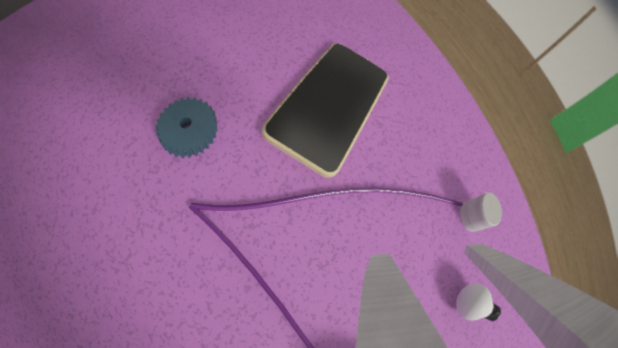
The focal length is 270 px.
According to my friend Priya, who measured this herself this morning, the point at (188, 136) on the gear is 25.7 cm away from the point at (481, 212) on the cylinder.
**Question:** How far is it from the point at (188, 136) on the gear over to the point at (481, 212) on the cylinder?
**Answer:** 25.7 cm

